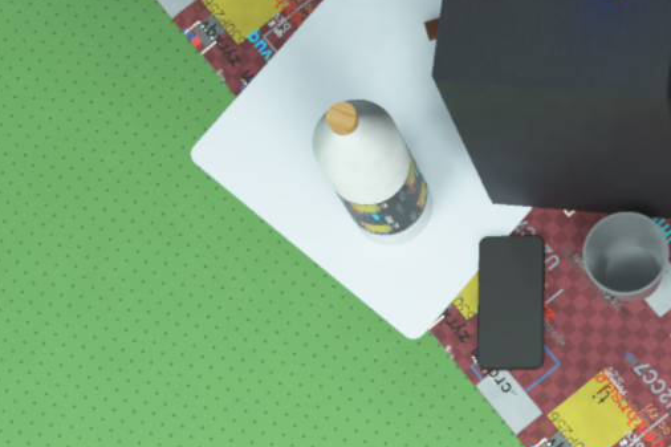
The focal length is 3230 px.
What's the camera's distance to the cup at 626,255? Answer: Around 341 cm.
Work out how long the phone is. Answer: Around 14 cm.
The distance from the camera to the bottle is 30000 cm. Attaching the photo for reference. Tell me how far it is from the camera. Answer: I think there's been a mix-up: it looks like 324 cm, not 30000 cm.
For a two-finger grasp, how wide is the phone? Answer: Around 7 cm.
